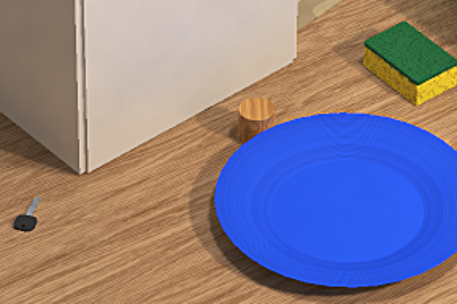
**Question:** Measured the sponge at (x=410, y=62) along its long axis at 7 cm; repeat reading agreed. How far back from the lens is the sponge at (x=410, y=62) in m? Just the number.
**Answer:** 3.2

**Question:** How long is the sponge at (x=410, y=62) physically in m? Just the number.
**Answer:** 0.07

